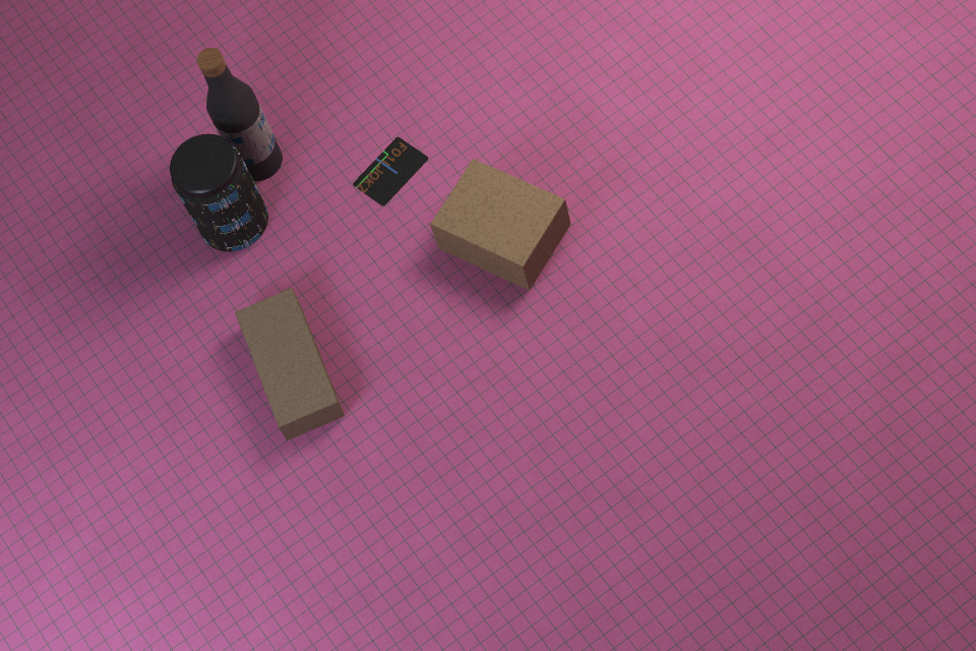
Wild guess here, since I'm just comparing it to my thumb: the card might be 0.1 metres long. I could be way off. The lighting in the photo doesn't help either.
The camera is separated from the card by 2.42 metres.
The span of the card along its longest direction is 0.08 metres.
